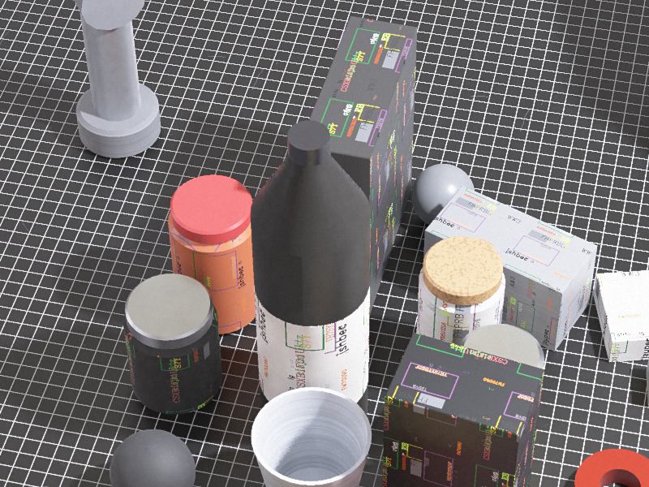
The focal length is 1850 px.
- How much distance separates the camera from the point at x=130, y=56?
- about 5.4 ft
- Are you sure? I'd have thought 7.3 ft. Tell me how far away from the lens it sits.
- about 5.4 ft
